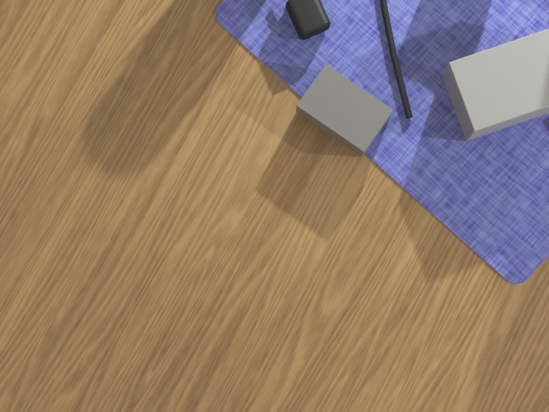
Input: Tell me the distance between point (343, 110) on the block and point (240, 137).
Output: 0.11 m
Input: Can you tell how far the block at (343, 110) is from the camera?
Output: 1.22 m
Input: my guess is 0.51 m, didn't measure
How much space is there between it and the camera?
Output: 1.22 m
